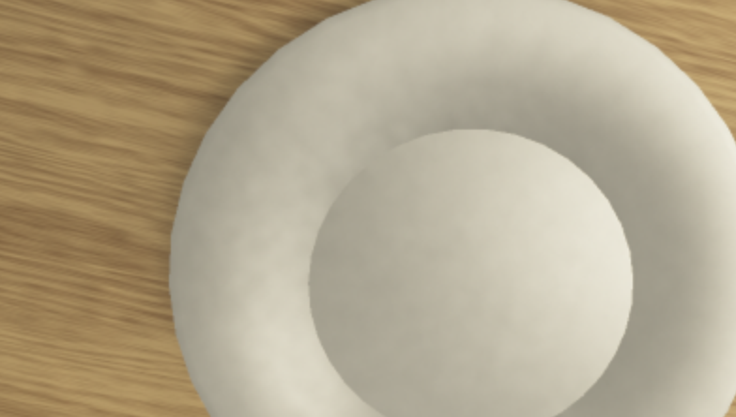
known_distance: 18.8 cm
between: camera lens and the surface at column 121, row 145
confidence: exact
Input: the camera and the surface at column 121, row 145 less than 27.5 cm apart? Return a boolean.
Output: True
